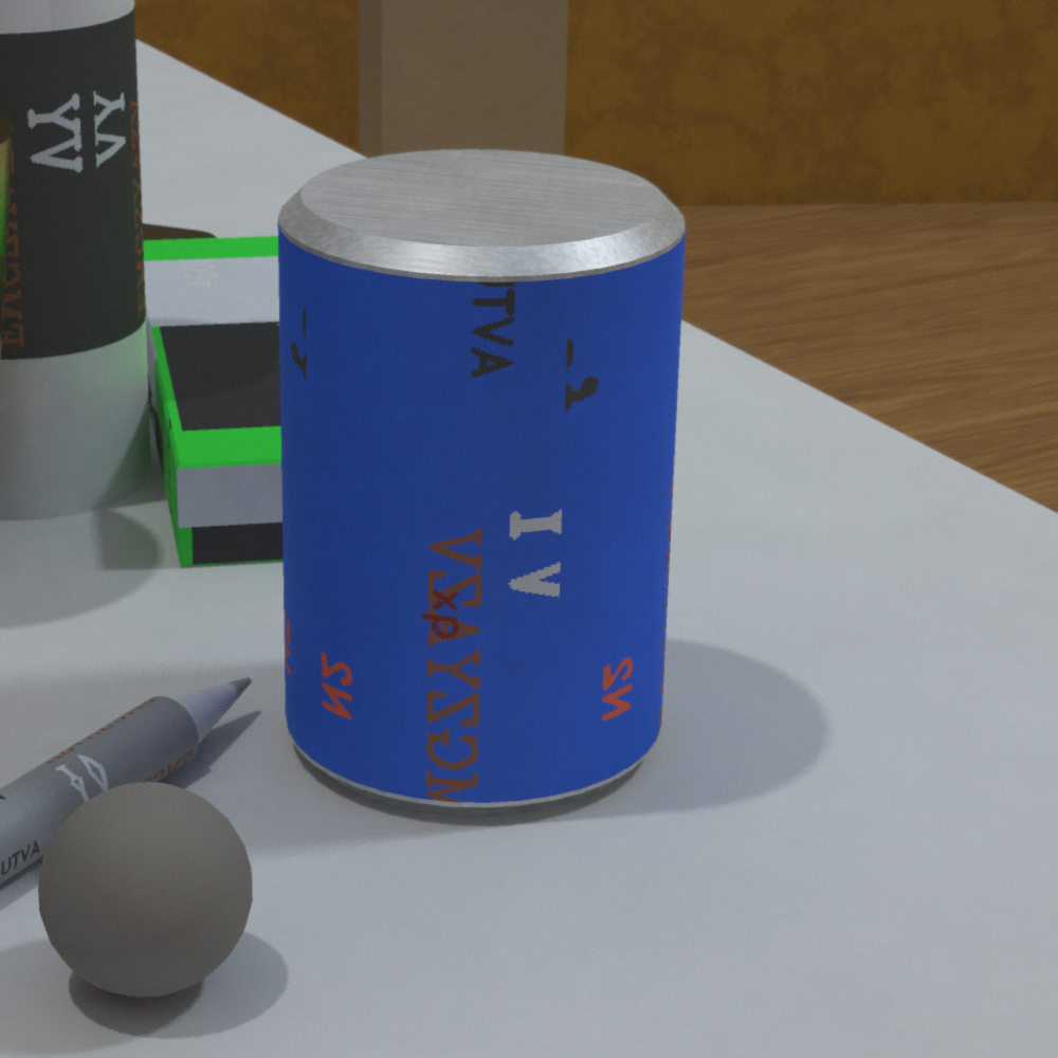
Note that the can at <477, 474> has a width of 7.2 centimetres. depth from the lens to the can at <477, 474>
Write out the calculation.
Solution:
True span = 7.2 cm (as stated)
Edge pixels: (281, 482), (673, 482)
Span in the image = 673 − 281 = 392 px
Focal length ≈ 2550 px
Depth = focal length × true span ÷ span in the image = 2550 × 7.2 ÷ 392 = 46.8 cm
